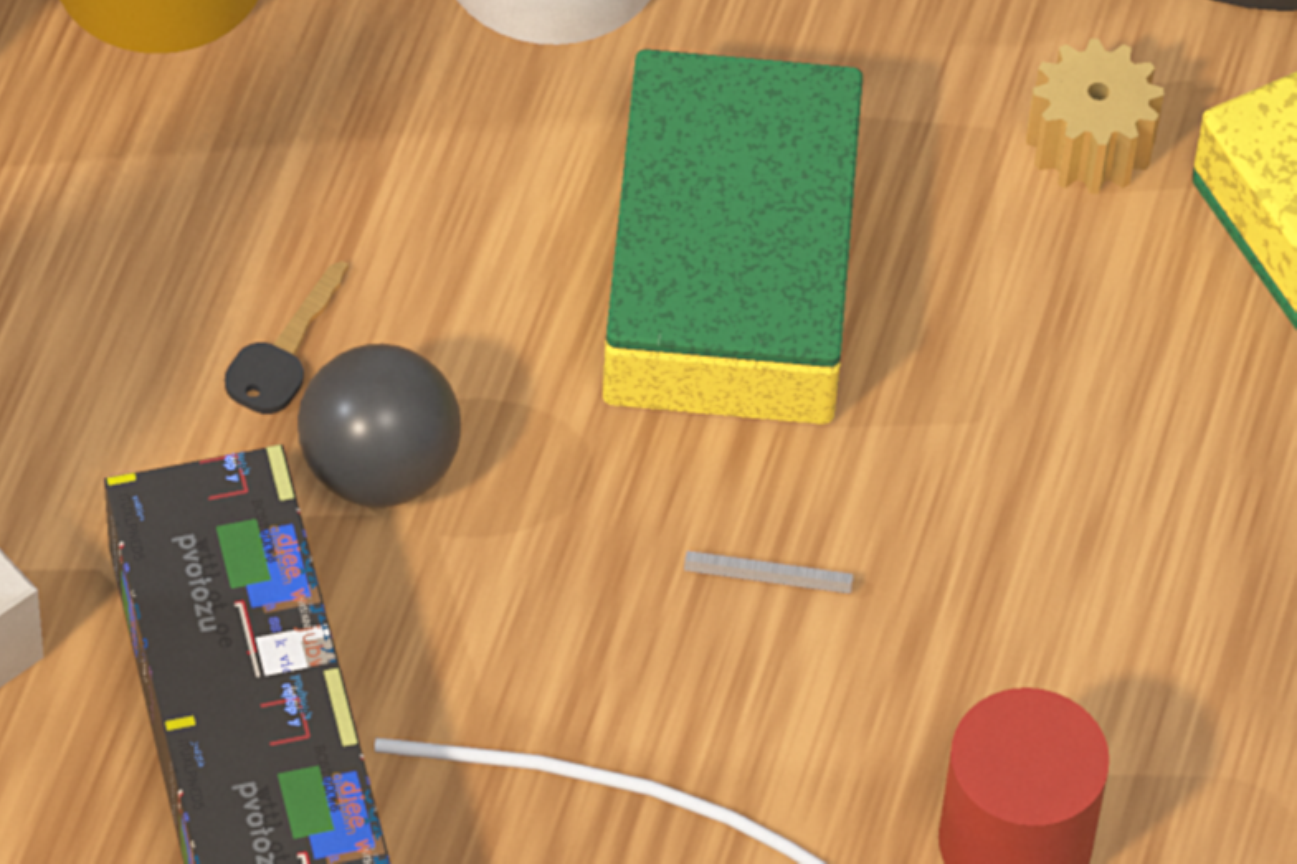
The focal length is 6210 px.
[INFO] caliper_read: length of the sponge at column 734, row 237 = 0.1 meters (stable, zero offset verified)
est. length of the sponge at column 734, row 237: 0.1 meters.
